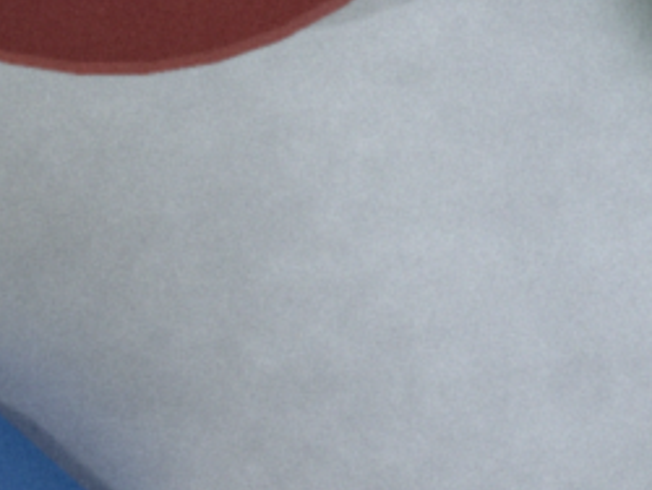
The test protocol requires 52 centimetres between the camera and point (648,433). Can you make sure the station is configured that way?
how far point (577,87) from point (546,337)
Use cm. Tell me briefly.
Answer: Somewhere around 8.8 centimetres.
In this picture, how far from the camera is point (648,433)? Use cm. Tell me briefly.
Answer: Close to 37.6 centimetres.
